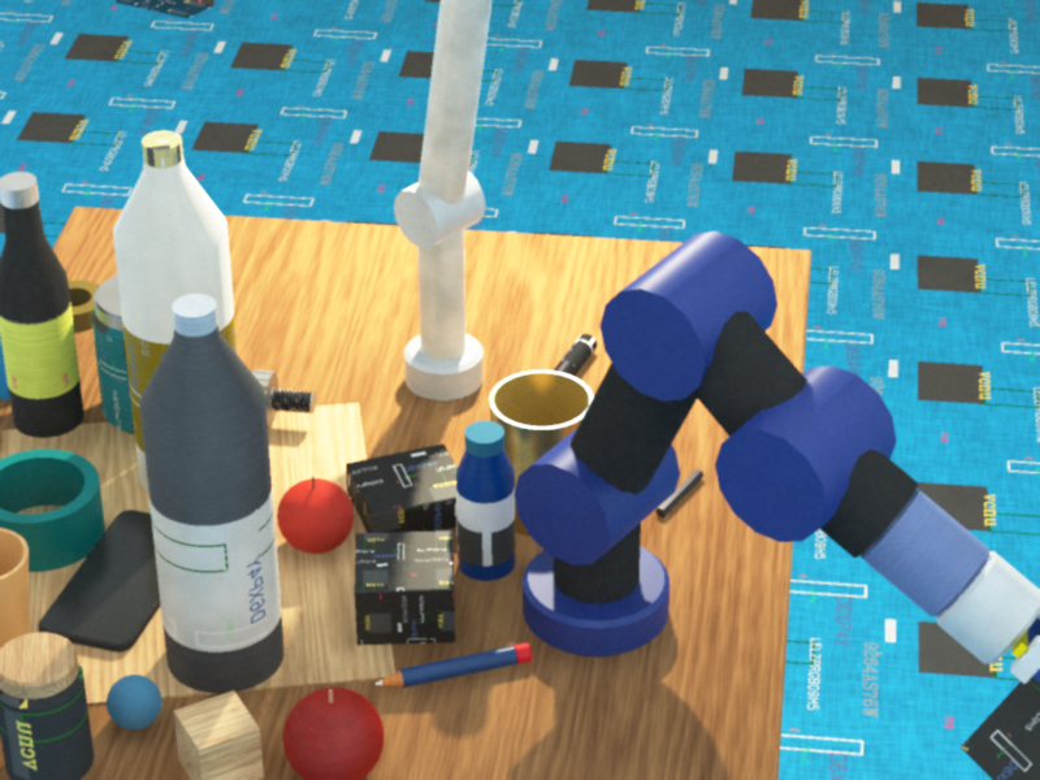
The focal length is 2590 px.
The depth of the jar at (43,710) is 1.78 meters.
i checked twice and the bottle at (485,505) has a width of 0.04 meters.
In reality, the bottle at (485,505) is 0.04 meters wide.
